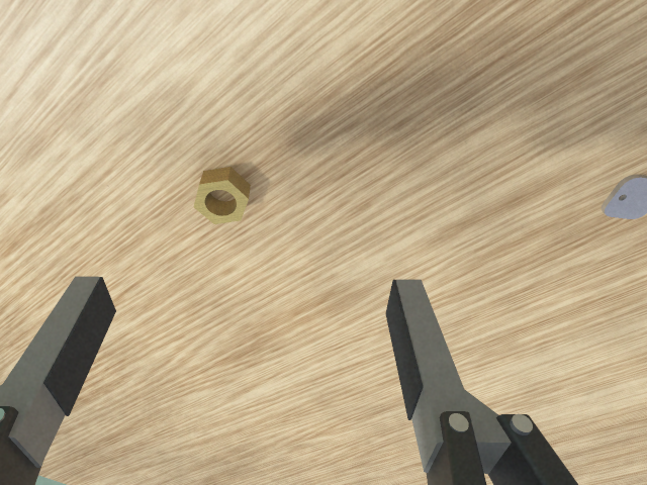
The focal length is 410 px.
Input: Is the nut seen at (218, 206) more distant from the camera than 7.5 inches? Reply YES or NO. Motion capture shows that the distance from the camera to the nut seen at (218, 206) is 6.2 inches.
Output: NO
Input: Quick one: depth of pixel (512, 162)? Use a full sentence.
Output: Along the camera's viewing axis, pixel (512, 162) is 6.2 inches out.
